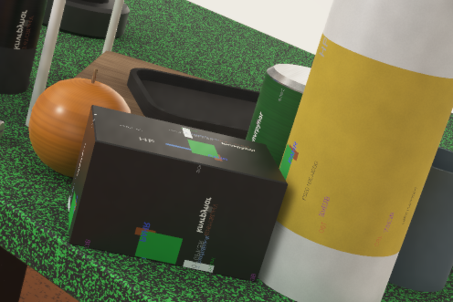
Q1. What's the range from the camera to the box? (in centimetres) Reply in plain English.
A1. The box is at a depth of 64.4 cm.

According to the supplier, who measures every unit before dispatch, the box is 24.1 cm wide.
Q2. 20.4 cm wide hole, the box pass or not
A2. No.

